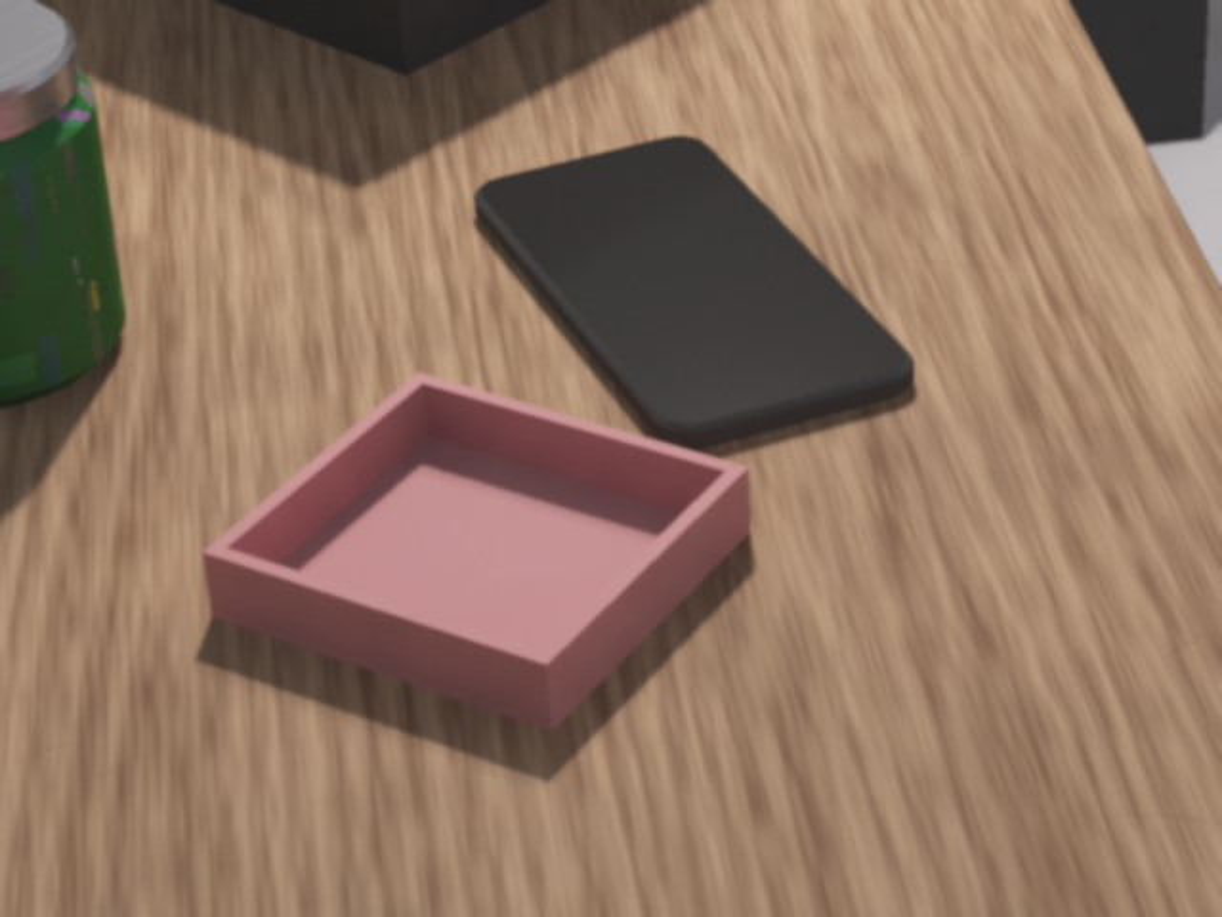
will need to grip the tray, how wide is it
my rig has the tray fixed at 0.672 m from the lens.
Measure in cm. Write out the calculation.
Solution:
Depth = 67.2 cm (as stated)
Endpoints: (276, 491), (674, 606)
Apparent span = √((674 - 276)² + (606 - 491)²) = 414 px
Focal length ≈ 3560 px
Actual span = depth × apparent span / focal length = 67.2 × 414 / 3560 = 7.8 cm
